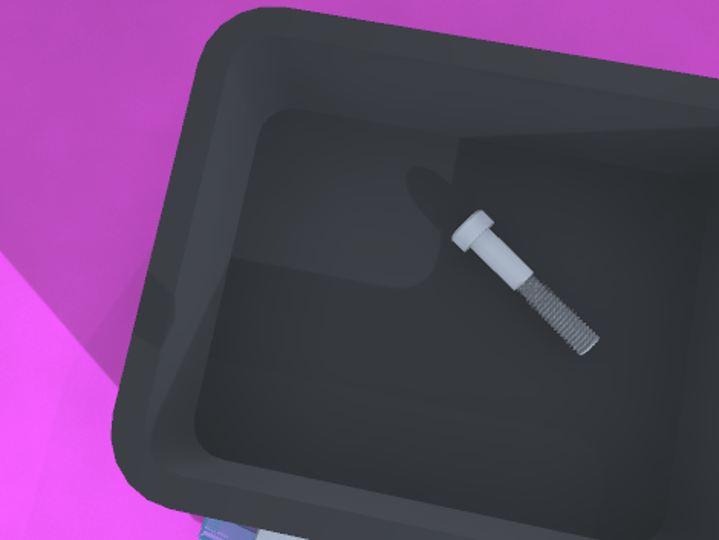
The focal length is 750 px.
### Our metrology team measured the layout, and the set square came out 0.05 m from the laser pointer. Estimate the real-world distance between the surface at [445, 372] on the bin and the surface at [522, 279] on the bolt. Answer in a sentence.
I'd say 0.035 m.

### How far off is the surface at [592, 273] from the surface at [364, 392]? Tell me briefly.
Estimated: 0.077 m.

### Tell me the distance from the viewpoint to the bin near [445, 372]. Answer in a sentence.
It's about 0.224 m away.

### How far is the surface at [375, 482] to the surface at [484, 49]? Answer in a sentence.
I'd say 0.123 m.

